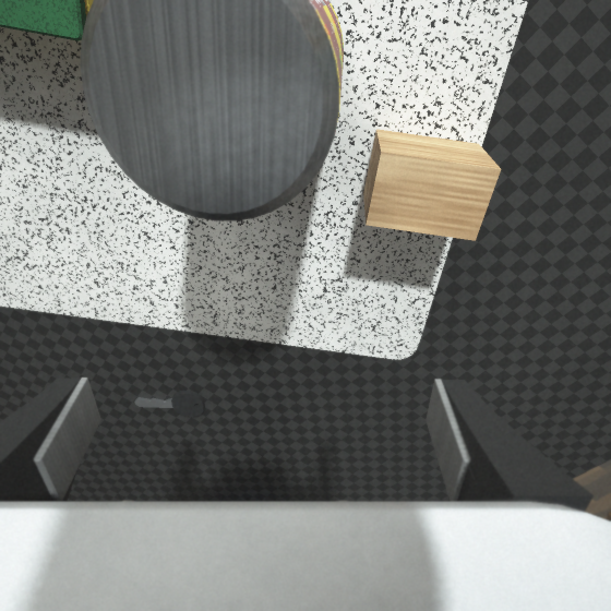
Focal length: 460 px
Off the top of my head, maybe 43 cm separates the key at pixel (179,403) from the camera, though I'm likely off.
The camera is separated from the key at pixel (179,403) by 35 cm.
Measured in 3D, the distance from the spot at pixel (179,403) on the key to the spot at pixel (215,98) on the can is 27 cm.
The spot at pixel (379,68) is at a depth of 22 cm.
